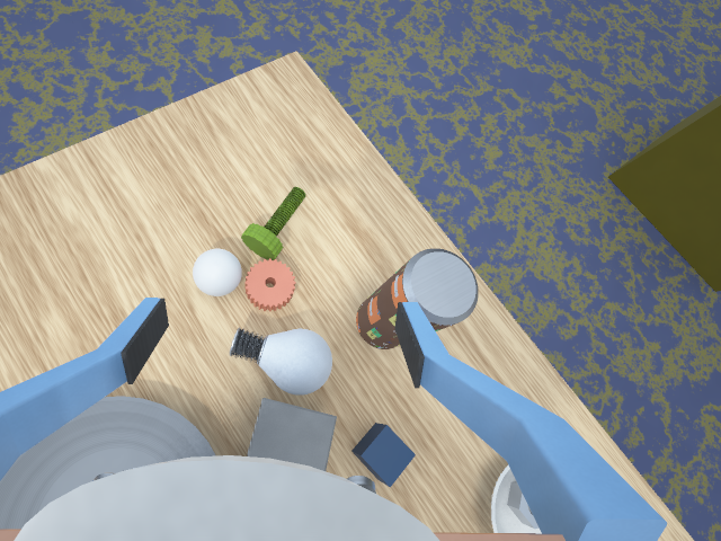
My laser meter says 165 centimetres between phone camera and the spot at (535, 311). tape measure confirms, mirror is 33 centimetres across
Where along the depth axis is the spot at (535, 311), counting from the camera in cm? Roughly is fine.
165 centimetres.

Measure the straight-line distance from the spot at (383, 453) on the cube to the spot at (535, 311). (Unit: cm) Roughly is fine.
141 centimetres

